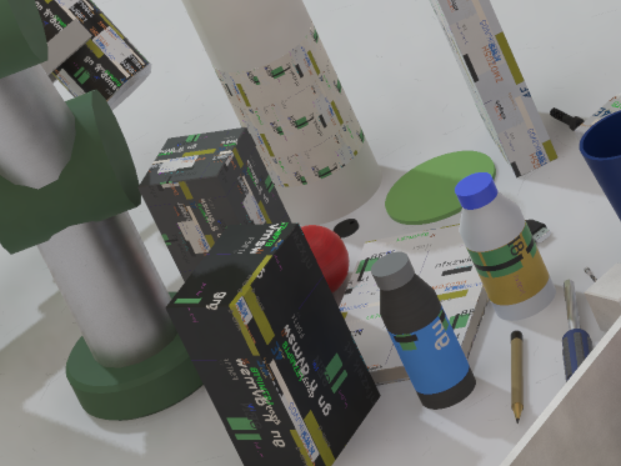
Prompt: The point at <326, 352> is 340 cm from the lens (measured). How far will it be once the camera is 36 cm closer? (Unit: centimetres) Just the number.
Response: 304

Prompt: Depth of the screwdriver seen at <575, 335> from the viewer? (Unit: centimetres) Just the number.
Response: 338

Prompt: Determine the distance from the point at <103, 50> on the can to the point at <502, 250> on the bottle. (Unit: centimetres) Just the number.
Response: 48

